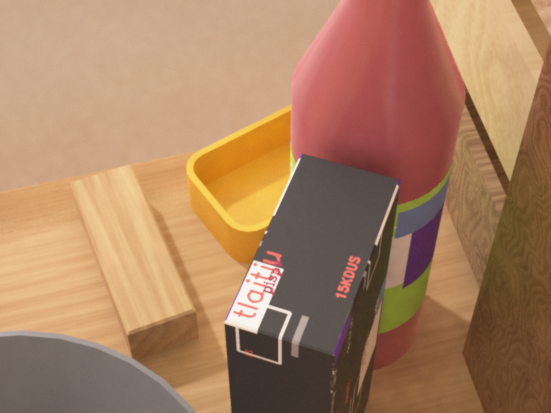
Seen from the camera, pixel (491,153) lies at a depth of 642 millimetres.
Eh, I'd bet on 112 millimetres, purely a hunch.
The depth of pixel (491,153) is 642 millimetres.
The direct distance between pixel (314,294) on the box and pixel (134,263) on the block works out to 224 millimetres.
